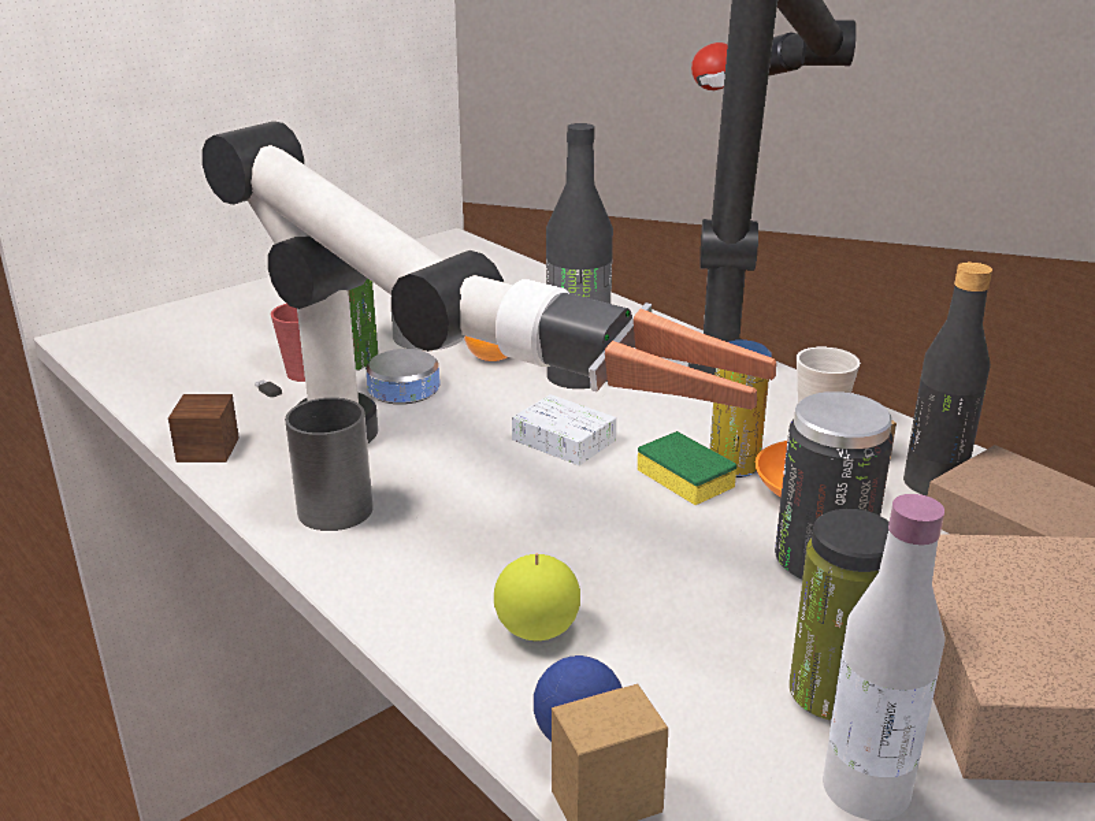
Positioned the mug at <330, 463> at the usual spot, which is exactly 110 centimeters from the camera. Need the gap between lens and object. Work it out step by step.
Distance: about 110.0 cm (your figure)
No estimate is needed, so the answer is 110.0 cm.
